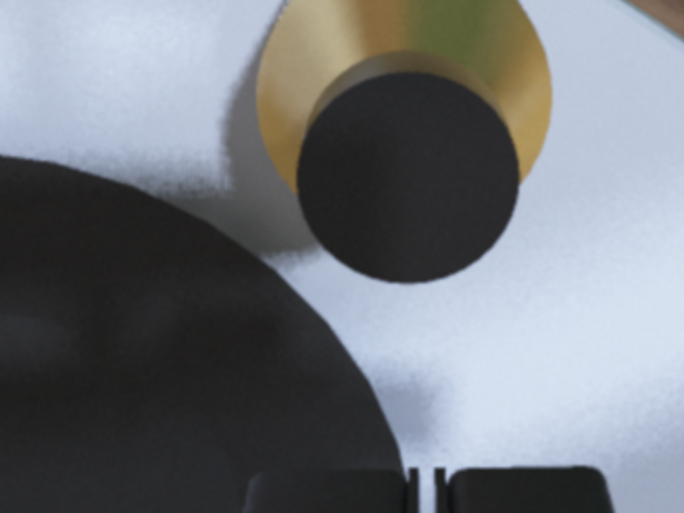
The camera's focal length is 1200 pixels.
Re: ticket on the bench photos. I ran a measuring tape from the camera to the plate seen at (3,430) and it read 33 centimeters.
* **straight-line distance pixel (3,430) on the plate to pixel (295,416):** 8 centimeters.
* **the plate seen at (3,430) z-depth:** 33 centimeters.
